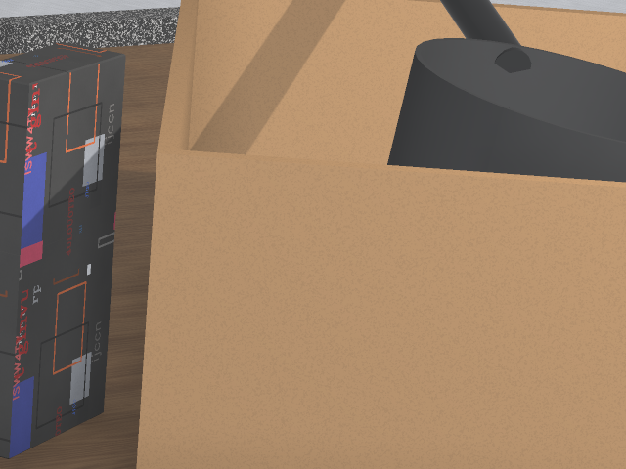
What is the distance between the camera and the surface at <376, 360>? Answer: Maybe 155 cm.
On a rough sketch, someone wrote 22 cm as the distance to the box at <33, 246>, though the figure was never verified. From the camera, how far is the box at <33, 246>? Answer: It's 158 cm away.
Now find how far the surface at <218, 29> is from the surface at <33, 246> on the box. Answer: Straight line: 36 cm.
